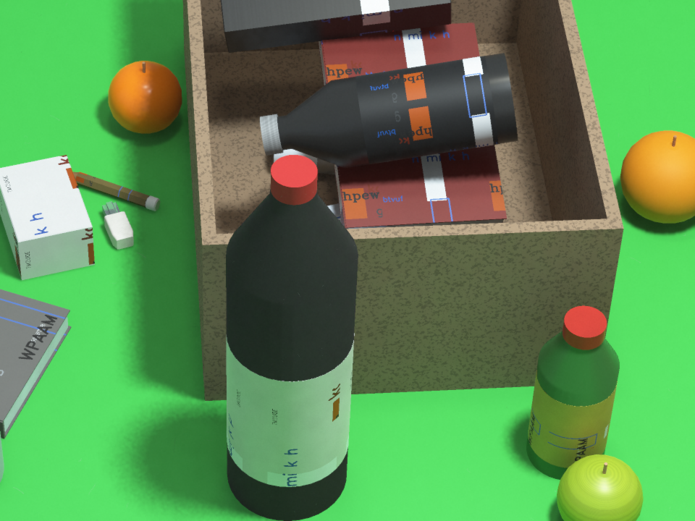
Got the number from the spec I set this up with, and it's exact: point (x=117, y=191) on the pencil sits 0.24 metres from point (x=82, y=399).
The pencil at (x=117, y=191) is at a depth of 2.18 metres.
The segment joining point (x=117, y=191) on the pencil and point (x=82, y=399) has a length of 0.24 metres.
